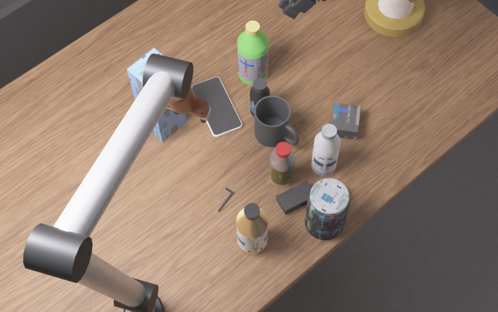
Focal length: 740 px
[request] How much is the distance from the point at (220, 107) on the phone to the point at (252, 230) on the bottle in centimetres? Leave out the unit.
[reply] 37
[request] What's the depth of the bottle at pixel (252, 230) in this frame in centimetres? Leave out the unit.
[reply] 141
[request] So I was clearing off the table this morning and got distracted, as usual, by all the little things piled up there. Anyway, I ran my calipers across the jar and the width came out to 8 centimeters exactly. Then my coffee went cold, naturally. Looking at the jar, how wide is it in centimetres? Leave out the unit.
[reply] 8
